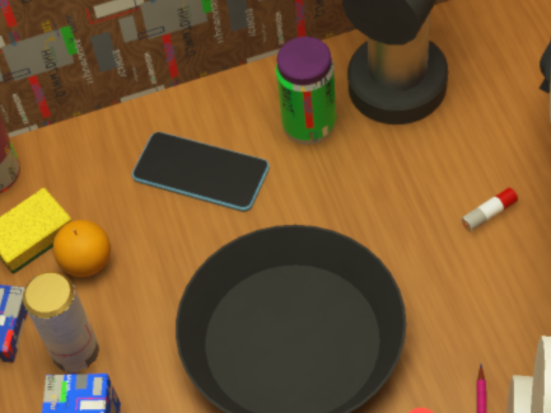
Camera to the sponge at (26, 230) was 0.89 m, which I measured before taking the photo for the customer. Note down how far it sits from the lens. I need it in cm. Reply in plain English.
Using the given value, 89 cm.

